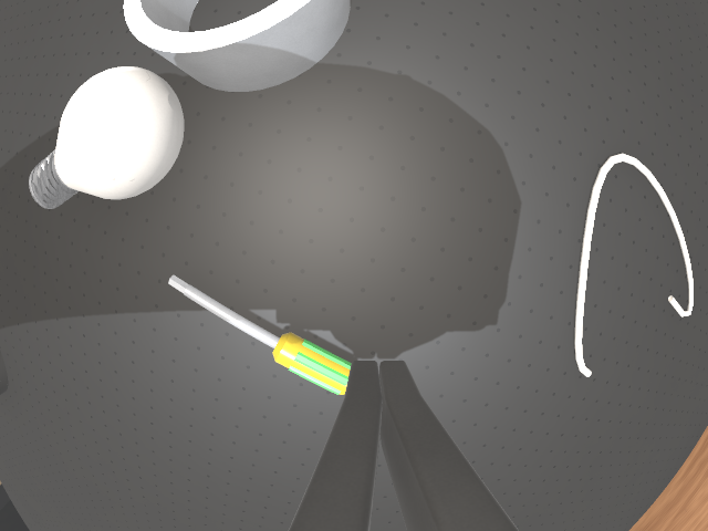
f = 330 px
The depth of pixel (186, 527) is 0.19 m.
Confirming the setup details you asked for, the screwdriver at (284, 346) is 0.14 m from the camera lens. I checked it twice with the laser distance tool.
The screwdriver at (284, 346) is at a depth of 0.14 m.
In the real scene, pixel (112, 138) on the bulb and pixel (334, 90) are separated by 0.1 m, point to point.
